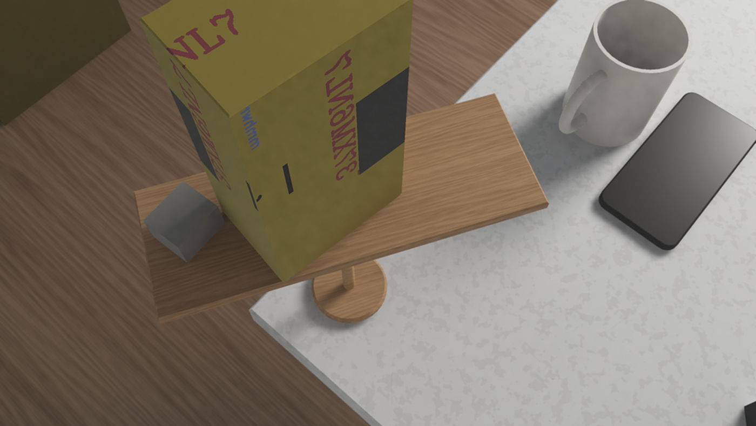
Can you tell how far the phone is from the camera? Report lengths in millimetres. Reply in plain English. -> The z-distance from the camera to the phone is 631 mm.
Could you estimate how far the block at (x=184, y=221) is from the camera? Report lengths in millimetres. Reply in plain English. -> The block at (x=184, y=221) sits 413 mm from the camera.
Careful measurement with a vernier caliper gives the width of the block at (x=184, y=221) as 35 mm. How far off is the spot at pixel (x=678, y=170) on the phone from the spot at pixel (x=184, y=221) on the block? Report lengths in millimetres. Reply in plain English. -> The direct distance between the spot at pixel (x=184, y=221) on the block and the spot at pixel (x=678, y=170) on the phone works out to 438 mm.
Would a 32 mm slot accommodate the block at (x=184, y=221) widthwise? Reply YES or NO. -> NO
